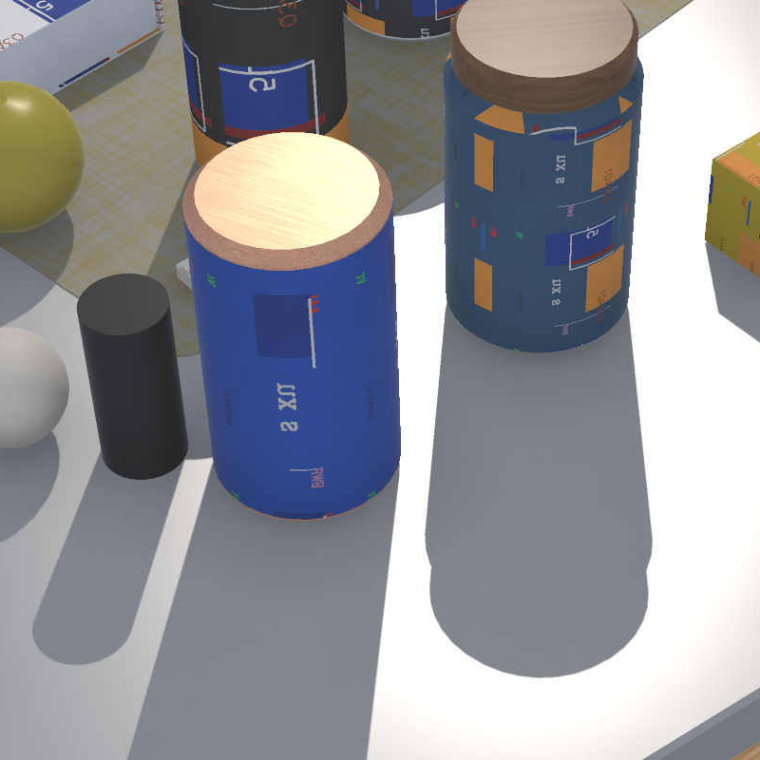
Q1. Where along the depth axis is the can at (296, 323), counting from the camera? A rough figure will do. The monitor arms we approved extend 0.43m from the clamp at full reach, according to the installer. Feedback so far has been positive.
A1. 0.66m

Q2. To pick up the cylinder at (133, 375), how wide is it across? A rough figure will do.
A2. 0.03m

